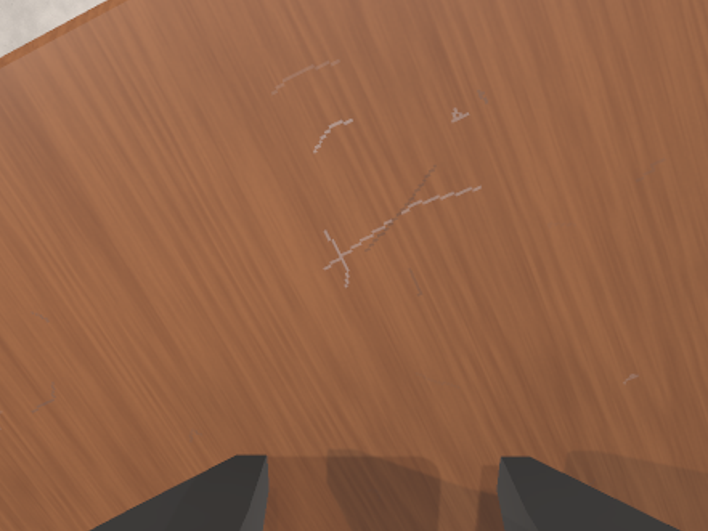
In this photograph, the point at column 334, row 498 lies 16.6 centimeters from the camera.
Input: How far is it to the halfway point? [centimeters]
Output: 8.3 centimeters
